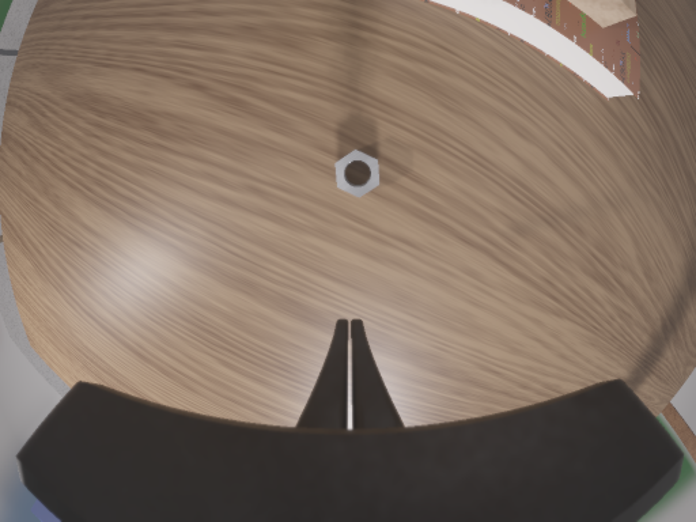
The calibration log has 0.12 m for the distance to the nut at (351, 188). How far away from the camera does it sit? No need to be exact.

0.12 m

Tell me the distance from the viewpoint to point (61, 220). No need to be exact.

around 0.15 m

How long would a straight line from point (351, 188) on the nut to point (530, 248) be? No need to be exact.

around 0.11 m

